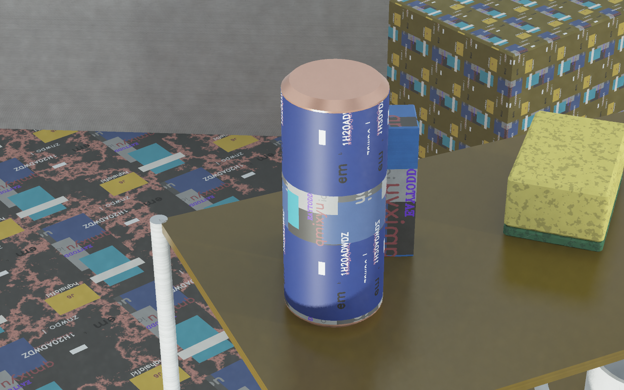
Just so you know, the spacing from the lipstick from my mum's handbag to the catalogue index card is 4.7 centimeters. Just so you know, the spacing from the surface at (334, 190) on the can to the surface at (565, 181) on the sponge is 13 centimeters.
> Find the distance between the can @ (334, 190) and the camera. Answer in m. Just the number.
0.49
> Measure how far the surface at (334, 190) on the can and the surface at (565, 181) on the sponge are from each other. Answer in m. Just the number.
0.13
